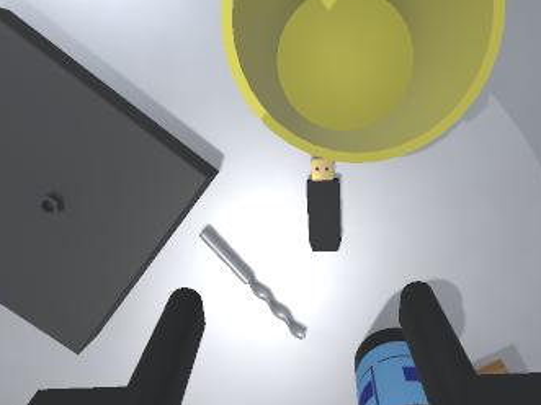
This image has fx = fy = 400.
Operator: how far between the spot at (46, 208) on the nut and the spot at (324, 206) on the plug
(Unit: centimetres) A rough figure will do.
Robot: 15
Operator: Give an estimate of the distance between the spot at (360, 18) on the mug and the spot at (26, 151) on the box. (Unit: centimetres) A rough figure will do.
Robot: 18
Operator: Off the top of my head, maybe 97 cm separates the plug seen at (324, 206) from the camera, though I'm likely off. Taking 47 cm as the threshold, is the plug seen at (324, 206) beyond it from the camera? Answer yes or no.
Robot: no
